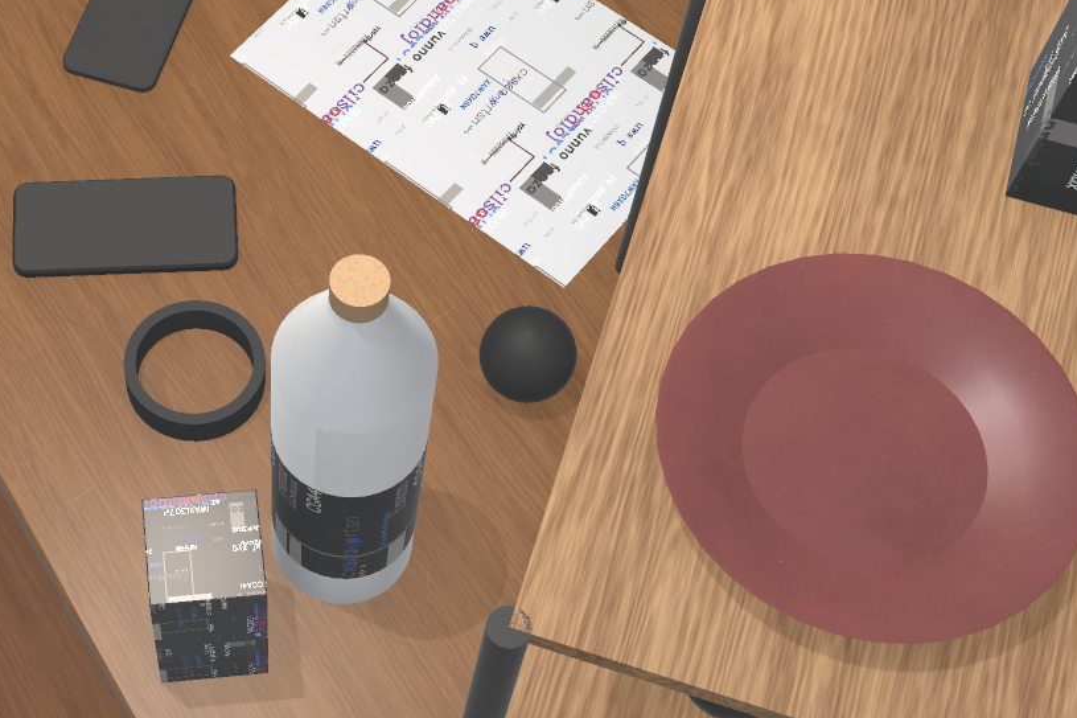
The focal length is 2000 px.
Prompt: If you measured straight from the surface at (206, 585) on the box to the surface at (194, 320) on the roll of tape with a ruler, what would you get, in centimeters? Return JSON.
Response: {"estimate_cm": 26.2}

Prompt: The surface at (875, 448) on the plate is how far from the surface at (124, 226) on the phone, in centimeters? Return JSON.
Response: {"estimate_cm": 61.5}

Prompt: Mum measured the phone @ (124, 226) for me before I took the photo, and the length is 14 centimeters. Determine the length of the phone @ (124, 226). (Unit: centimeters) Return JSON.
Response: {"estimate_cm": 14}

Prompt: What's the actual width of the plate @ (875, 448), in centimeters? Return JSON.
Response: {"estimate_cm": 17.6}

